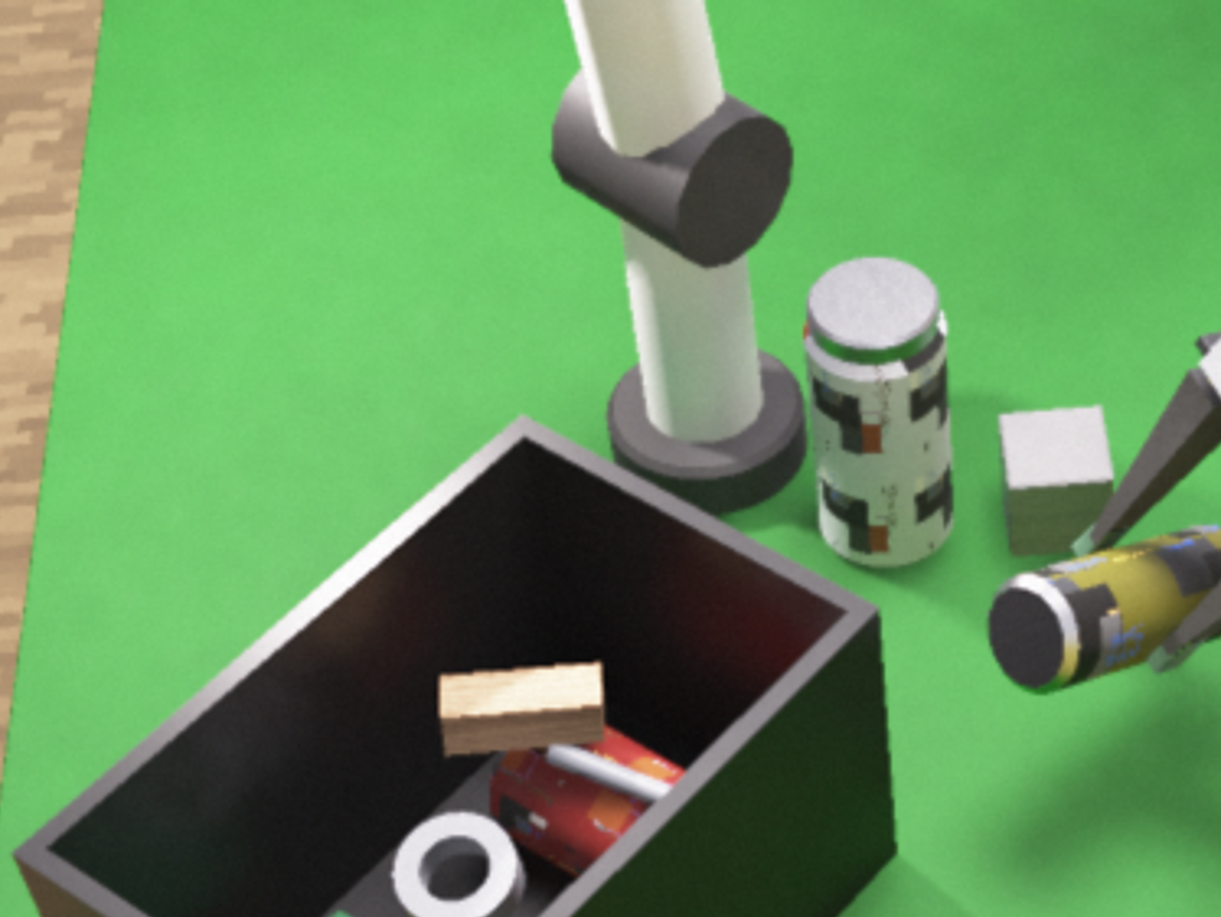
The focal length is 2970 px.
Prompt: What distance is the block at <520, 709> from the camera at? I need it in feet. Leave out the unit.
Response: 4.2

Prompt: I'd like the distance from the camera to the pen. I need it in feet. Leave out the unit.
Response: 4.3

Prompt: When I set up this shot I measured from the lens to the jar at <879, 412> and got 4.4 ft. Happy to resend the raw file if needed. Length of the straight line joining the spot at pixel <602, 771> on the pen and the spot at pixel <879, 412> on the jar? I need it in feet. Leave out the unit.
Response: 0.7

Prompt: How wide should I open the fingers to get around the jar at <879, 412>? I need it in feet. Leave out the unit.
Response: 0.2

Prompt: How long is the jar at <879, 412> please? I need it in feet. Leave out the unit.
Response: 0.5

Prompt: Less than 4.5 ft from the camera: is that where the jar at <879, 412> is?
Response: yes

